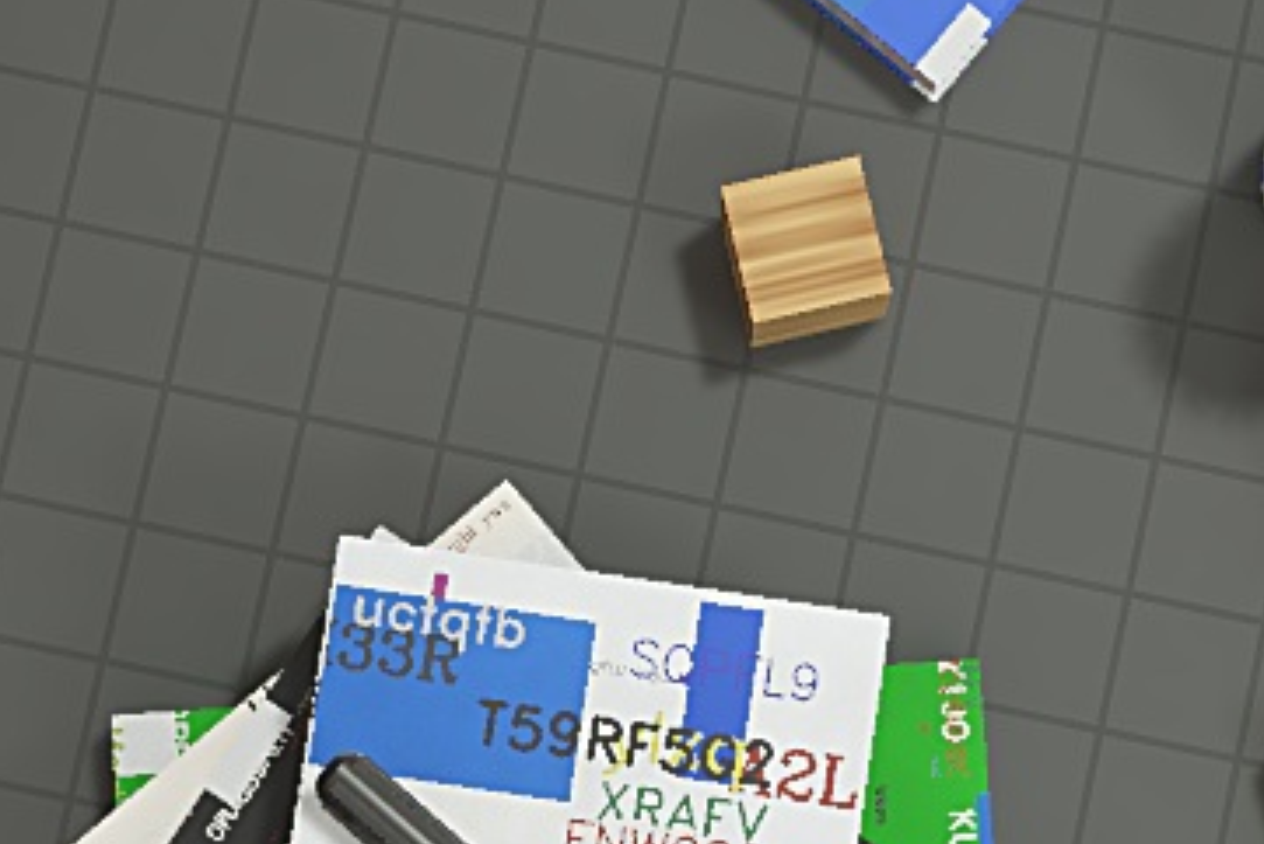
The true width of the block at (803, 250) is 0.038 m.
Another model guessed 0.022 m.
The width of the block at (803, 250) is 0.038 m.
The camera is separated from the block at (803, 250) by 1.111 m.
